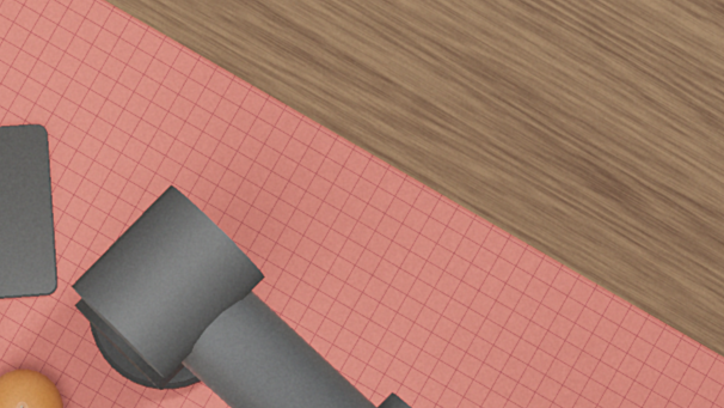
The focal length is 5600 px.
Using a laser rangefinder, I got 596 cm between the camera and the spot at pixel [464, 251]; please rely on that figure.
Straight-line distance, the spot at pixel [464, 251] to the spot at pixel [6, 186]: 49 cm.
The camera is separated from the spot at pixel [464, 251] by 596 cm.
